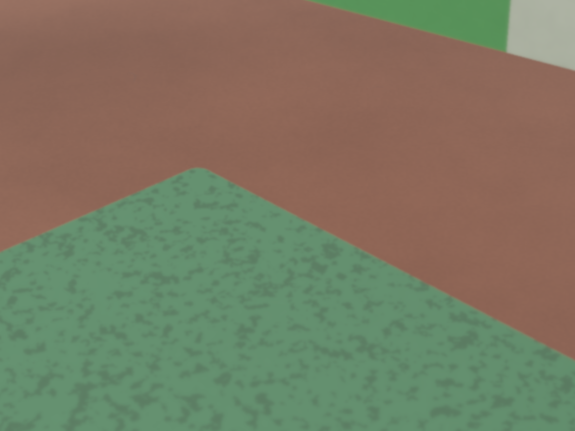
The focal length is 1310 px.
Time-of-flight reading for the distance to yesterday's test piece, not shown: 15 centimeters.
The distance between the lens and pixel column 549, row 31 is 214 centimeters.
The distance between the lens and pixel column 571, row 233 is 27 centimeters.
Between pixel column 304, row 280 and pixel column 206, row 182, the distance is 3 centimeters.
